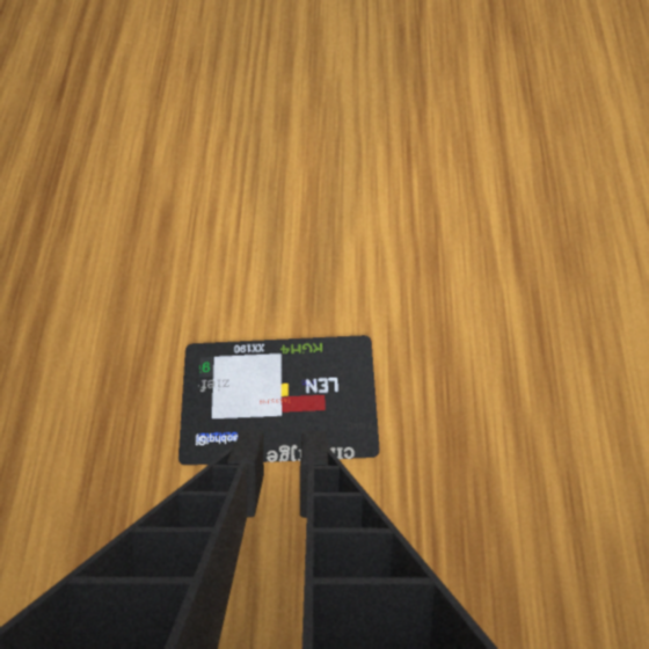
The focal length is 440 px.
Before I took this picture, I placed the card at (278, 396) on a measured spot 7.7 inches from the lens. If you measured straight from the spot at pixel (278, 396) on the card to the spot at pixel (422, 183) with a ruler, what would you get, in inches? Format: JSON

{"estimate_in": 5.1}

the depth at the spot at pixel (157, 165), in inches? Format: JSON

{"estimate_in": 9.4}

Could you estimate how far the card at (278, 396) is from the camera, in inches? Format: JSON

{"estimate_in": 7.7}

